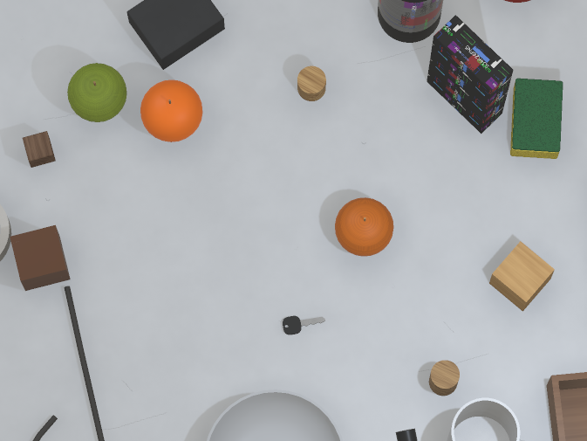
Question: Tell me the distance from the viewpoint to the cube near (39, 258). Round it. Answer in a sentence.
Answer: The distance between the lens and the cube near (39, 258) is 3.1m.

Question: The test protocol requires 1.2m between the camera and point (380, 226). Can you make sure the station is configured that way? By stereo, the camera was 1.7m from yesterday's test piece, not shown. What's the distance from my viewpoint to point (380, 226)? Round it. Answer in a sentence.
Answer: Relative to the camera, point (380, 226) sits at a depth of 3.1m.

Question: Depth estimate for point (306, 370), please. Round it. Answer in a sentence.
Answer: In camera coordinates, point (306, 370) has a depth of 3.1m.

